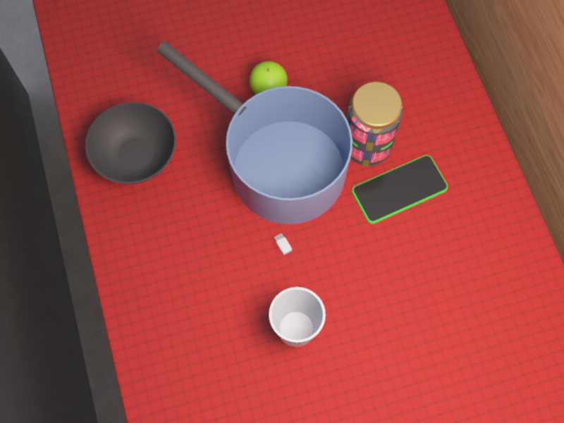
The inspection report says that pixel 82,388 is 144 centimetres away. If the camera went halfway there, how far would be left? Going by the figure you gave, it's 72 centimetres.
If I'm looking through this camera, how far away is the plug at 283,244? 94 centimetres from the camera.
